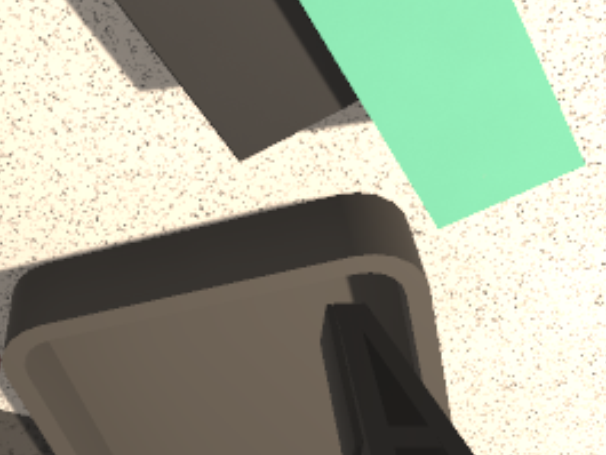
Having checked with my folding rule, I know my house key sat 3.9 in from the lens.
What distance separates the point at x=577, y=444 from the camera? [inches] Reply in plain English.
Relative to the camera, the point at x=577, y=444 sits at a depth of 17.1 in.

